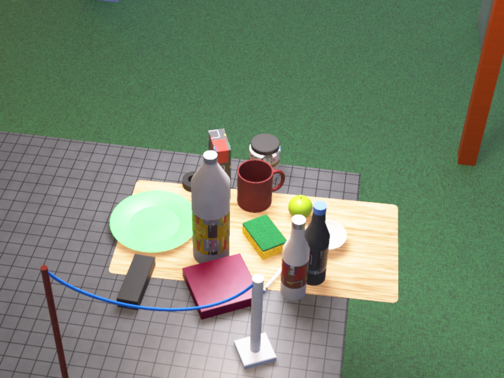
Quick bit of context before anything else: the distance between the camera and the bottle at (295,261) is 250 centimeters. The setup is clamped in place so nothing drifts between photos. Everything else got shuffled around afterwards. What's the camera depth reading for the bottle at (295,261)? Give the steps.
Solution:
Distance = 250.0 cm (your figure)
So the depth is 250.0 cm.
